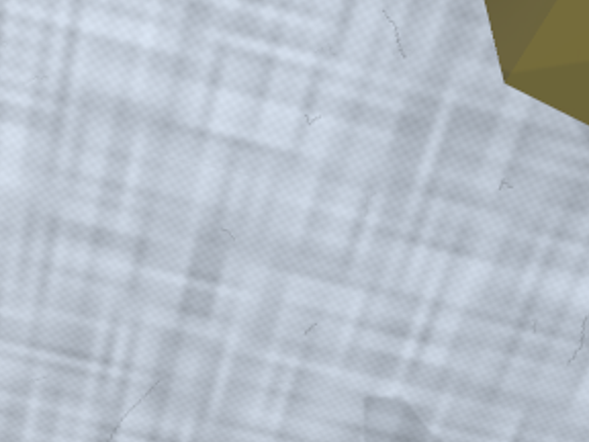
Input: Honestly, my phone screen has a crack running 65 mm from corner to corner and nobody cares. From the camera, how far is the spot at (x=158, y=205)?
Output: 204 mm.
